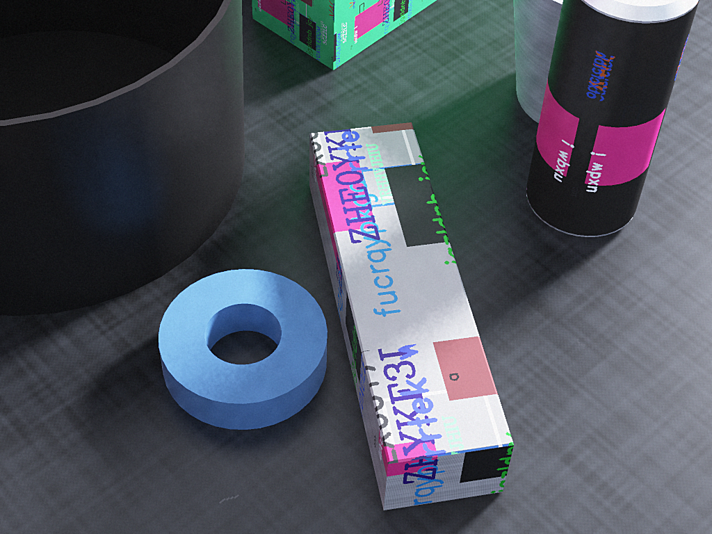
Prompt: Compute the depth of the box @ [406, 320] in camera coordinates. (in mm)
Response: 494 mm

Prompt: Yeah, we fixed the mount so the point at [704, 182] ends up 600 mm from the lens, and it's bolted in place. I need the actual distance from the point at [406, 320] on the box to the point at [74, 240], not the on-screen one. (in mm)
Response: 141 mm

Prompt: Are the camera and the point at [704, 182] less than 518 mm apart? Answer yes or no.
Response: No

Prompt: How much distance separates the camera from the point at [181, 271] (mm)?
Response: 553 mm

